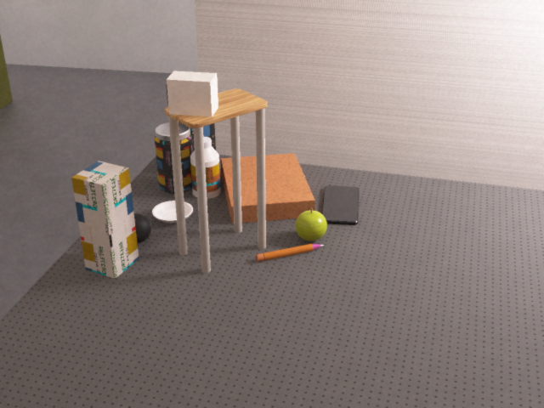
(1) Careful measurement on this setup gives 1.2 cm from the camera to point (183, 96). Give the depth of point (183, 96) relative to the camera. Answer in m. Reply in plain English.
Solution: That 1.2 cm doesn't fit this picture. I'd estimate 1.179 meters.
